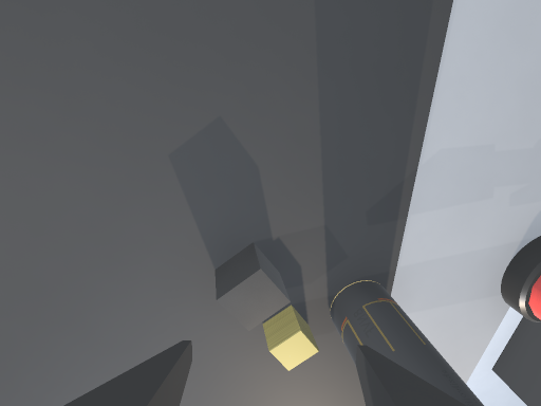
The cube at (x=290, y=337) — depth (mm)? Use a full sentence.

Measured from the camera, the cube at (x=290, y=337) is 235 millimeters away.

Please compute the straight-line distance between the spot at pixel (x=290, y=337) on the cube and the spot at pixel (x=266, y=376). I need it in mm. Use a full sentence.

A straight line from the spot at pixel (x=290, y=337) on the cube to the spot at pixel (x=266, y=376) would be 79 millimeters long.

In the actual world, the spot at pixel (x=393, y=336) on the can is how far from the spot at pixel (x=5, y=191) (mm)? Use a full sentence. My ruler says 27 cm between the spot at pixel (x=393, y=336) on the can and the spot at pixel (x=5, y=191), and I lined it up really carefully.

A string stretched from the spot at pixel (x=393, y=336) on the can to the spot at pixel (x=5, y=191) would measure 270 millimeters.

